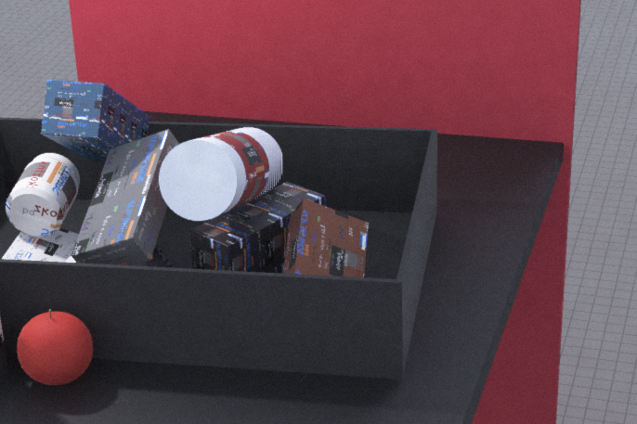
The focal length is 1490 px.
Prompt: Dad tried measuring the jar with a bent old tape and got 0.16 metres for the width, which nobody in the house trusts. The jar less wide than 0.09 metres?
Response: Yes.

